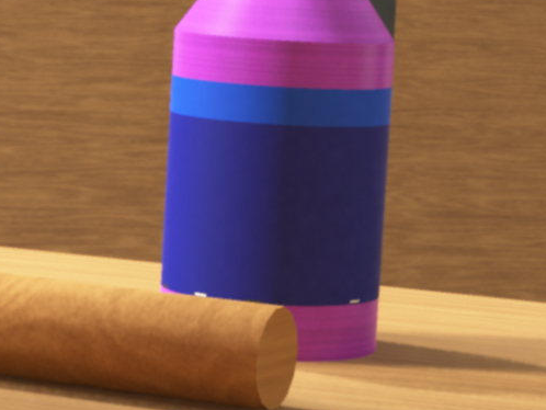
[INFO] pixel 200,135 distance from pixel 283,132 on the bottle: 2.4 cm
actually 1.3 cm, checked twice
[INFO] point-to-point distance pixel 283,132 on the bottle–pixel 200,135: 1.3 cm
